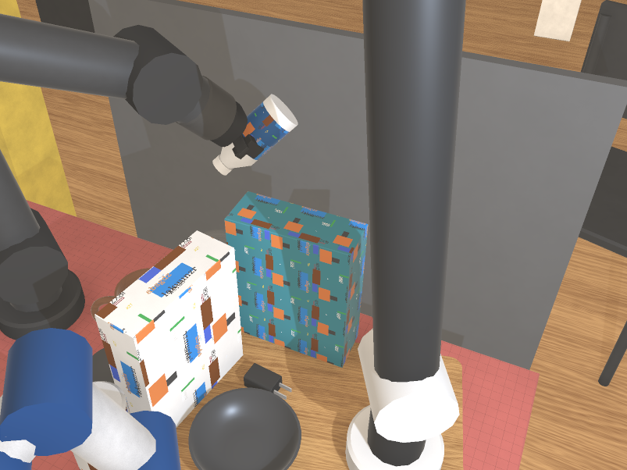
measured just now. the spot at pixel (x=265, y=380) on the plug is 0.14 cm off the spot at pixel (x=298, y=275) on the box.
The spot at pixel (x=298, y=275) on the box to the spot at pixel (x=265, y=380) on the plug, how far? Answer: It looks closer to 0.141 m, so I'd double-check that 0.14 cm.
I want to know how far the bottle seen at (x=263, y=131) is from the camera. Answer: Roughly 0.917 m.
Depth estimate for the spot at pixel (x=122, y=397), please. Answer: Its depth is about 0.653 m.
